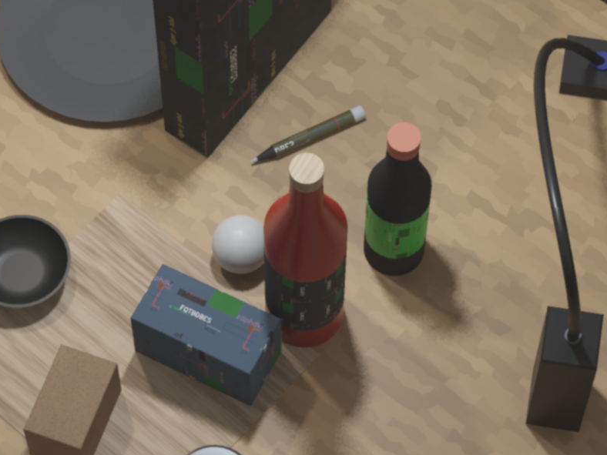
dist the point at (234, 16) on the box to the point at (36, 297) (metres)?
0.34 metres.
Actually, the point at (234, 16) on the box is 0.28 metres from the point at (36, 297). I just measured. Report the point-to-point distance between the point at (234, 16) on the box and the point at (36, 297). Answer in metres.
0.28 metres.
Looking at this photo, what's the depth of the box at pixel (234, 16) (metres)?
1.9 metres.
